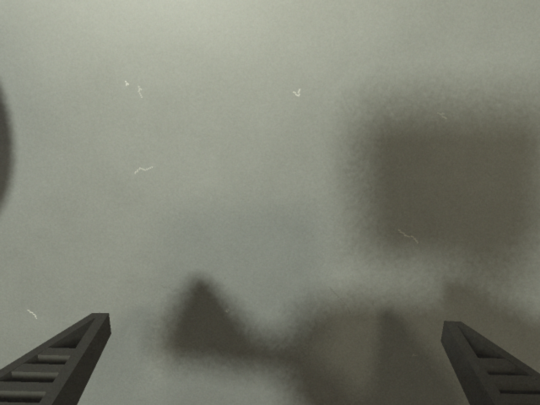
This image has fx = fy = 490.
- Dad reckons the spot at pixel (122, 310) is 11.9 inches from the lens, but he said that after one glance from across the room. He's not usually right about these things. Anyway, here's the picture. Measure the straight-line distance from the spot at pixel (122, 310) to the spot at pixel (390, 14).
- The distance from the spot at pixel (122, 310) to the spot at pixel (390, 14) is 5 inches.
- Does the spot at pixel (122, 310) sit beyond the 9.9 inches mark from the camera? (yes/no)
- No
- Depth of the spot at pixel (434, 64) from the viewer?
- The distance from the camera to the spot at pixel (434, 64) is 5.4 inches.
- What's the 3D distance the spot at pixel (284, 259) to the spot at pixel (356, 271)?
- Straight-line distance, the spot at pixel (284, 259) to the spot at pixel (356, 271): 0.9 inches.
